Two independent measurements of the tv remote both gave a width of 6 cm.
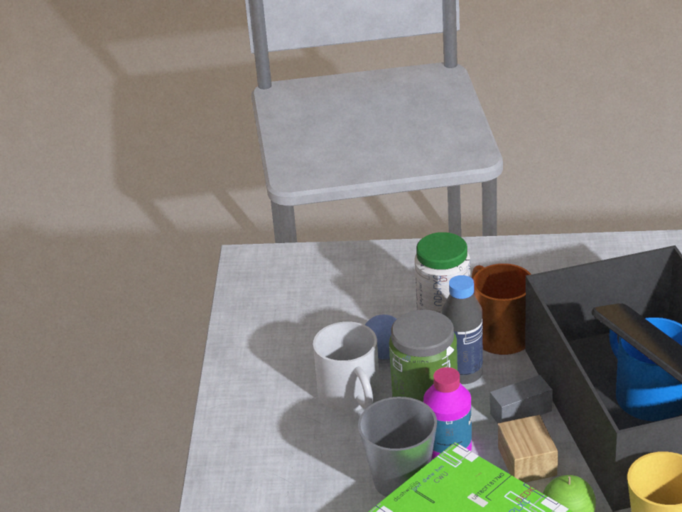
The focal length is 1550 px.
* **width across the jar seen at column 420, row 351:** 8 cm
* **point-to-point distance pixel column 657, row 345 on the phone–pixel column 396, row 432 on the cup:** 32 cm
